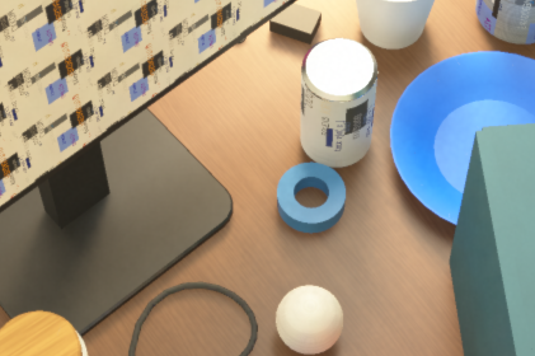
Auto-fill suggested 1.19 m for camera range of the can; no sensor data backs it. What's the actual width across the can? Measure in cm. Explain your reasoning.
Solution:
Depth: about 128.9 cm
Opposite edges: (302, 102), (374, 103)
Apparent span = sqrt((374 - 302)^2 + (103 - 102)^2) = 72 px
Focal length: about 1480 px
Real span = depth * apparent span / focal length = 128.9 * 72 / 1480 = 6.3 cm
